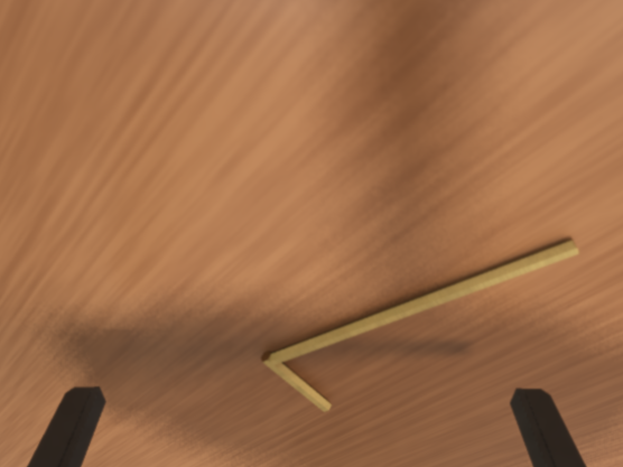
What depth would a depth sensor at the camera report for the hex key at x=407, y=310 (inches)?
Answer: 3.9 inches
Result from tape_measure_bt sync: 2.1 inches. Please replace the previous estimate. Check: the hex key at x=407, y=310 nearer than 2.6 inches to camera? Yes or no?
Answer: Yes
